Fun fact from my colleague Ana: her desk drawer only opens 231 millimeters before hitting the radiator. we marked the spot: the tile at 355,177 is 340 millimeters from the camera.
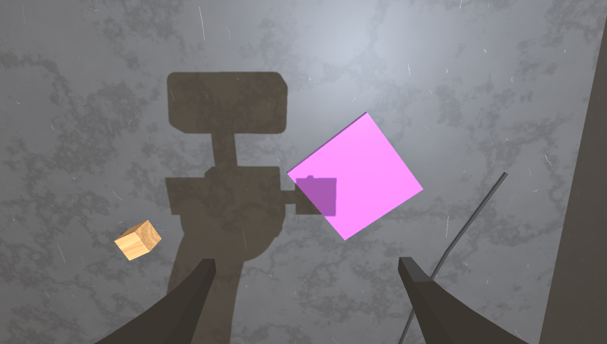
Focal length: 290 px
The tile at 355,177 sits 340 millimeters from the camera.
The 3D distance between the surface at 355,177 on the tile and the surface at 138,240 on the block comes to 274 millimeters.
